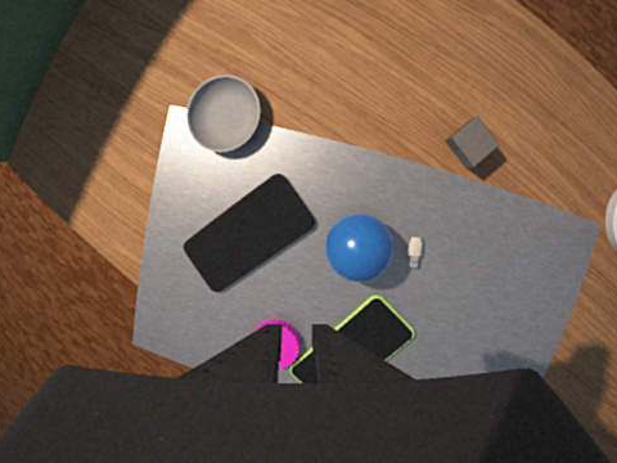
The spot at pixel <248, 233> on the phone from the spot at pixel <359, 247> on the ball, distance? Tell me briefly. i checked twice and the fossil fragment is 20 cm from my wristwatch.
Roughly 13.2 cm.
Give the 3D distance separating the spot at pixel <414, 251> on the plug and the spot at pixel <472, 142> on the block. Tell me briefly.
Approximately 12.6 cm.
